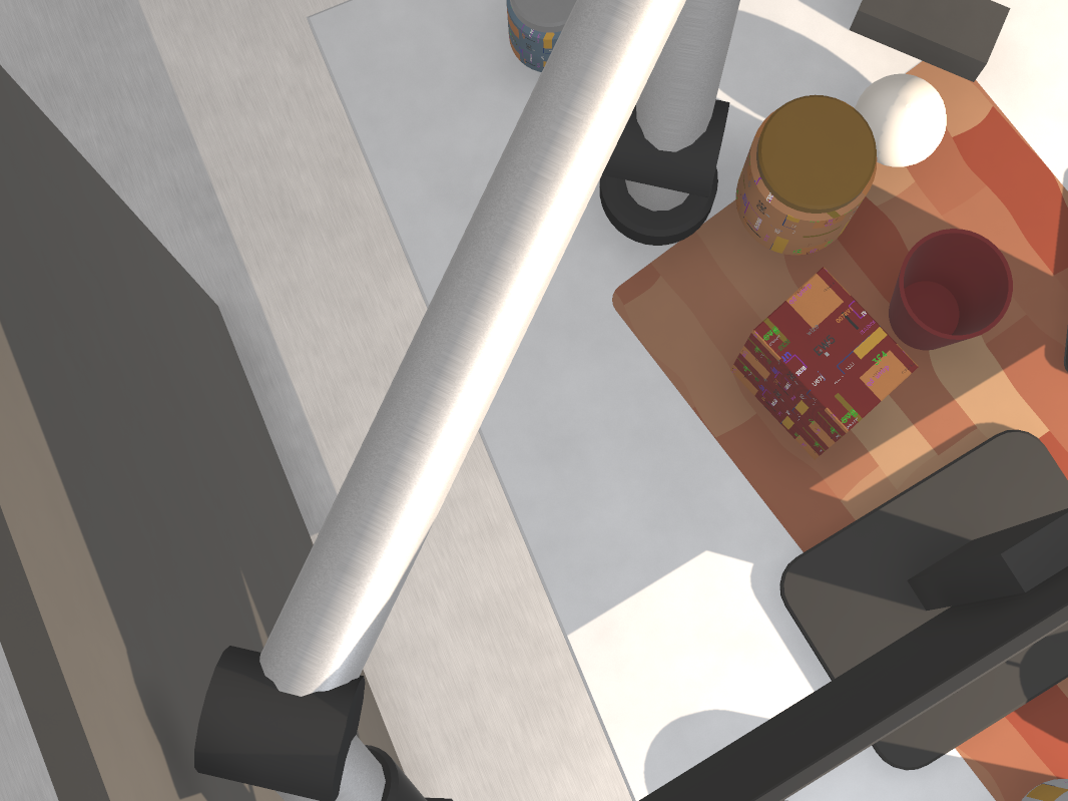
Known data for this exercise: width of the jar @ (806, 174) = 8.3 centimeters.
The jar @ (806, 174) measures 8.3 centimeters across.
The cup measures 8.4 centimeters across.
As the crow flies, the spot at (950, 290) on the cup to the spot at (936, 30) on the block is 18.9 centimeters.
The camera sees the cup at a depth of 130.8 centimeters.
